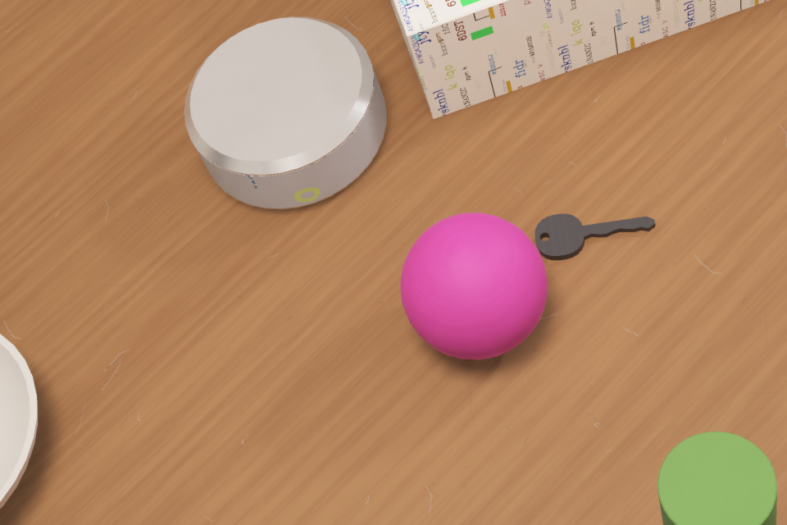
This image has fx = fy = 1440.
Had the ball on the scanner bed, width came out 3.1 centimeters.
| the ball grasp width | 3.1 centimeters. |
